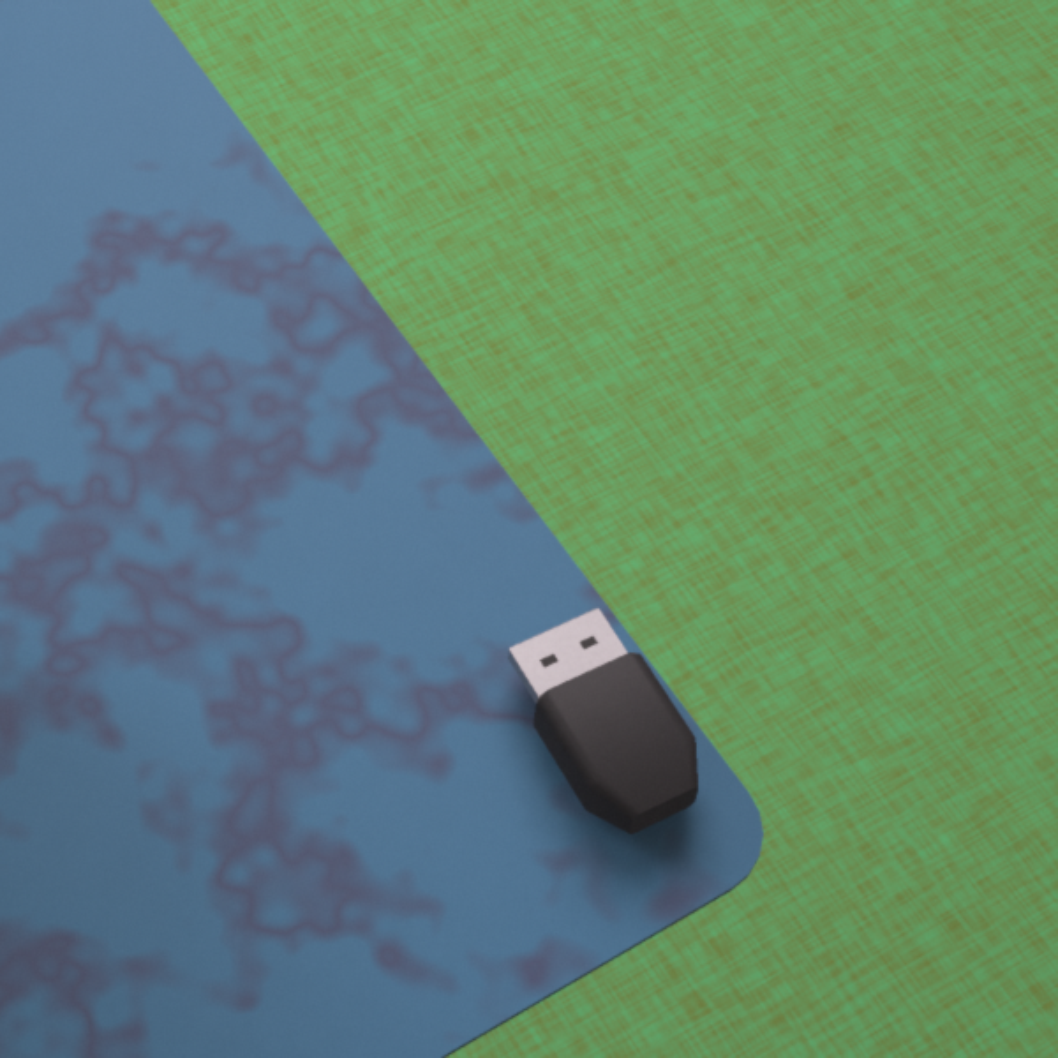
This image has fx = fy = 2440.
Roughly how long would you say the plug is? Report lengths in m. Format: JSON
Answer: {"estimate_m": 0.03}
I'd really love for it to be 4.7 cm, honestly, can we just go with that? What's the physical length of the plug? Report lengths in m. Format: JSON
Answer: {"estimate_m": 0.03}
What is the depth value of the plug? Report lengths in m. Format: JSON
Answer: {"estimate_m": 0.321}
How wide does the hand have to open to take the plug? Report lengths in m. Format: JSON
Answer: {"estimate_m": 0.017}
